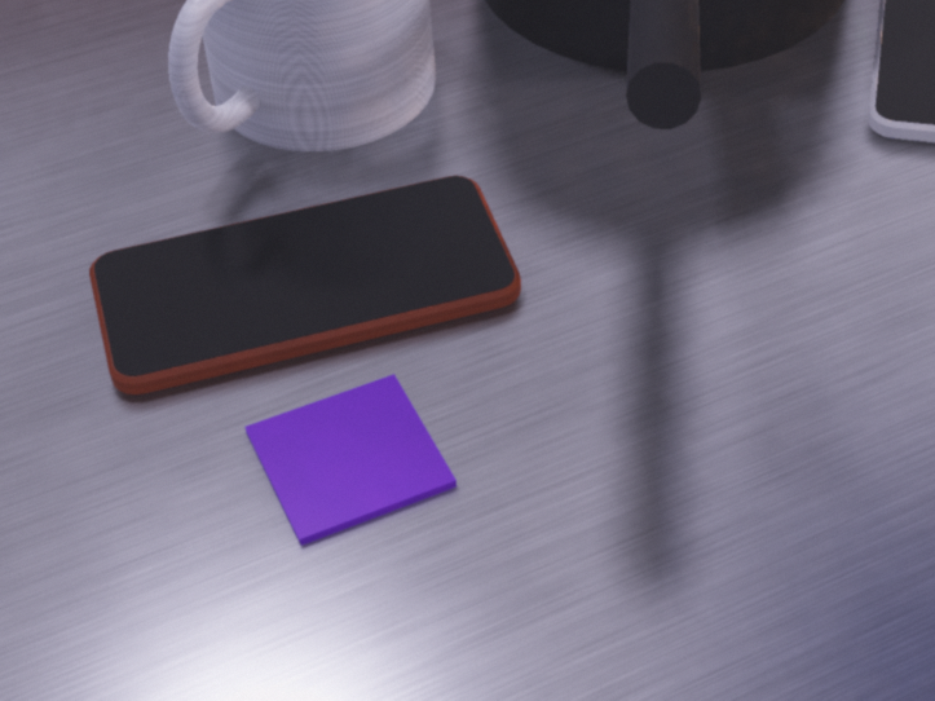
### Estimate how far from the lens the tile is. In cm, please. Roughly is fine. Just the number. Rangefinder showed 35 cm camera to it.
35

